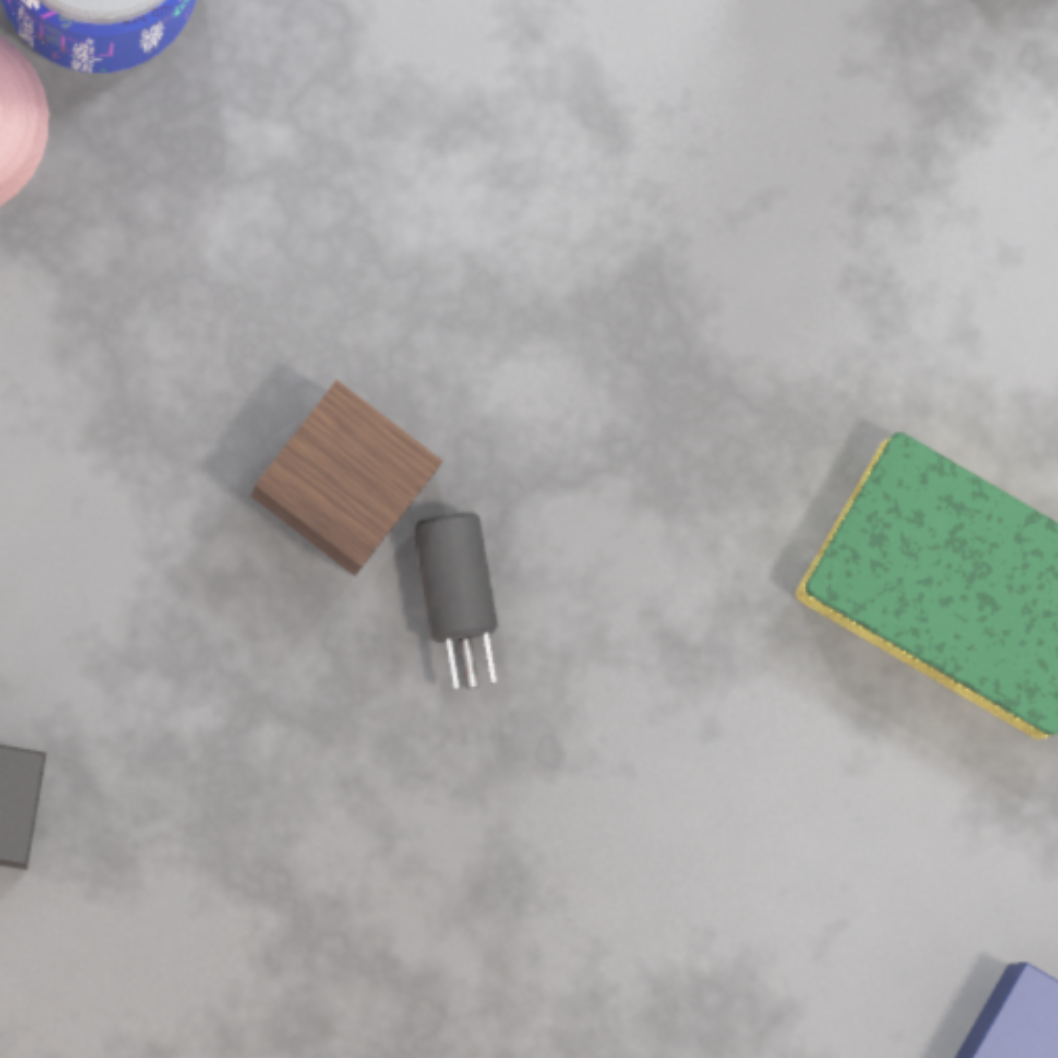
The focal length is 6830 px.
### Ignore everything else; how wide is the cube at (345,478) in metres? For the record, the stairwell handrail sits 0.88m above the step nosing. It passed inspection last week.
0.05

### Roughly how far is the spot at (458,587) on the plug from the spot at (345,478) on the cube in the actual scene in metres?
0.05

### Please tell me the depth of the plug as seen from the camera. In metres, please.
2.31

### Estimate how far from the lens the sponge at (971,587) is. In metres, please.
2.3

